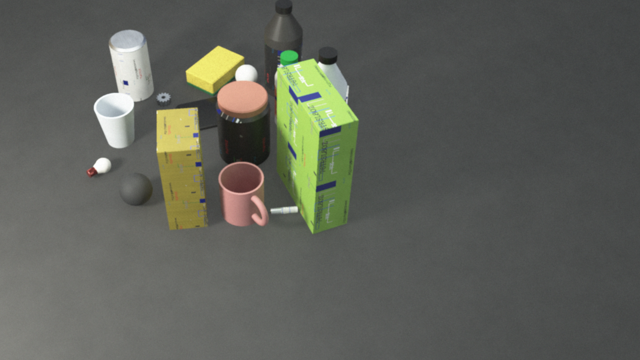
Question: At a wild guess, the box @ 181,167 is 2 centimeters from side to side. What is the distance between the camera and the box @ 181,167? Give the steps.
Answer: Real span ≈ 6.2 cm
Opposite edges: (160, 170), (203, 166)
Apparent span = √((203 - 160)² + (170 - 166)²) = 43 px
Focal length ≈ 710 px
Distance from the camera = focal length × real span / apparent span = 710 × 6.2 / 43 = 102.4 cm
